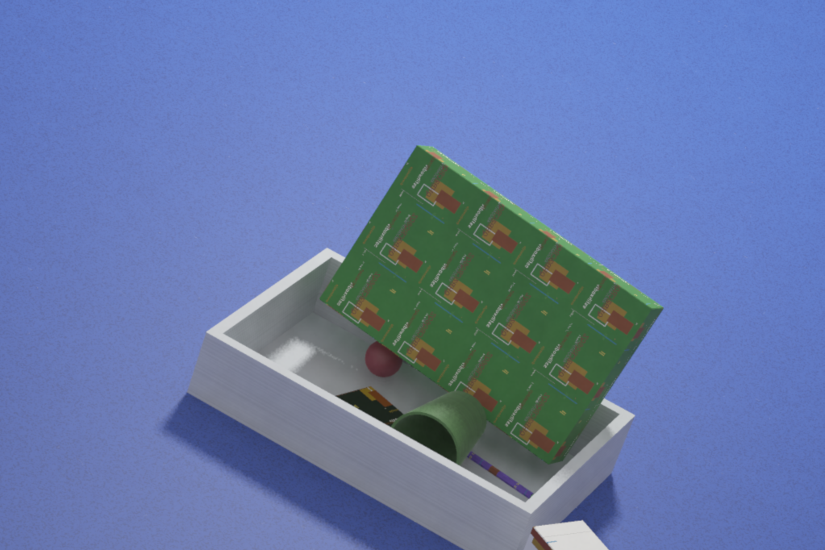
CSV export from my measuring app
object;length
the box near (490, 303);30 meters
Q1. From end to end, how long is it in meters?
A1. That 30 meters doesn't fit this picture. I'd estimate 0.31 meters.

